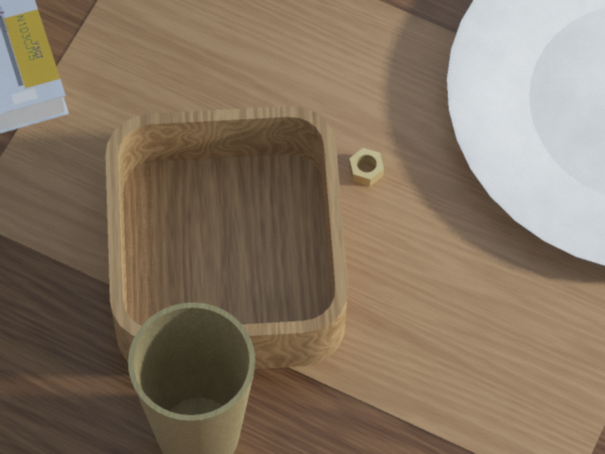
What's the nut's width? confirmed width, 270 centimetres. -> About 2 centimetres, going by the photo. Is 270 centimetres a typo?
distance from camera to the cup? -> Approximately 123 centimetres
